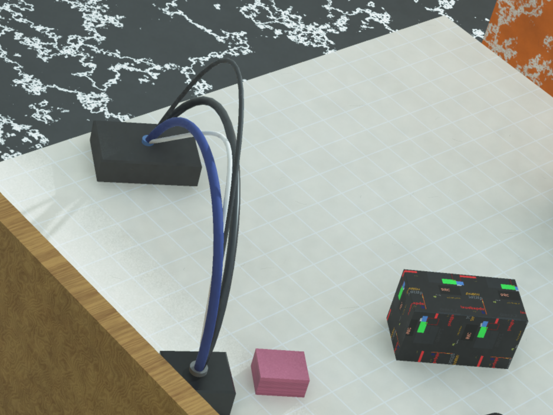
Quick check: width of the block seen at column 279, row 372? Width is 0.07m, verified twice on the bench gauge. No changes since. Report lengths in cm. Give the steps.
Actual size = 7.0 cm (from the question)
Answer: 7.0 cm
